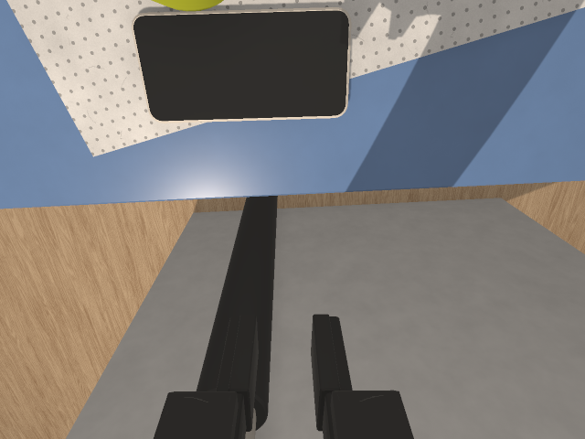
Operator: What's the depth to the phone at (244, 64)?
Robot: ~25.3 cm
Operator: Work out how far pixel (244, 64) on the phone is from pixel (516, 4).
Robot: ~20 cm
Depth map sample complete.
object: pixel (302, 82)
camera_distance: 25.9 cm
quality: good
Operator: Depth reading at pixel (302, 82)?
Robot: 25.9 cm
